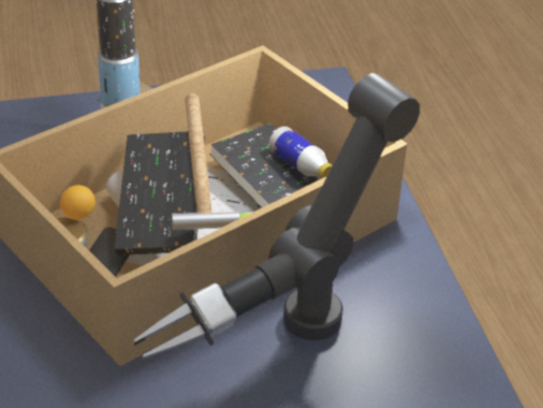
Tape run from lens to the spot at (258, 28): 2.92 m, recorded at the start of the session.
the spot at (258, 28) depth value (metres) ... 2.92
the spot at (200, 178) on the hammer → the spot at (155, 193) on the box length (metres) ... 0.07
